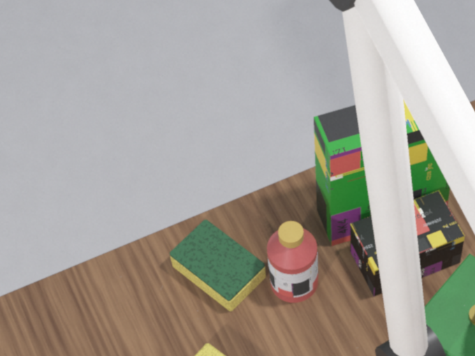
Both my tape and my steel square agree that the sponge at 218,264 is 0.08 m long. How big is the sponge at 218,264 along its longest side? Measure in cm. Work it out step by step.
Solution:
Physical size = 8.0 cm (your figure)
There's nothing to calculate: the length is 8.0 cm.
